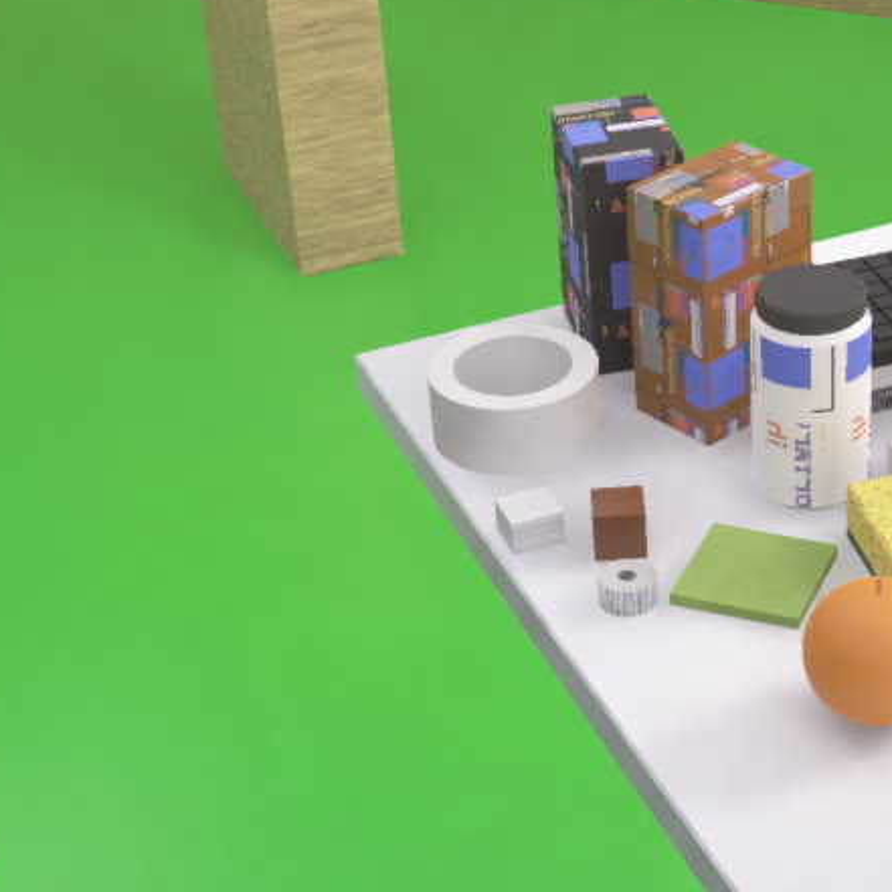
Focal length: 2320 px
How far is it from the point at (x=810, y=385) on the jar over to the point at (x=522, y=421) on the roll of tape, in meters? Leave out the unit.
0.19
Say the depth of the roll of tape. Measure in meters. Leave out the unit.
1.42
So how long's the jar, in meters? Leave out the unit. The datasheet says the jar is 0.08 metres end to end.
0.08
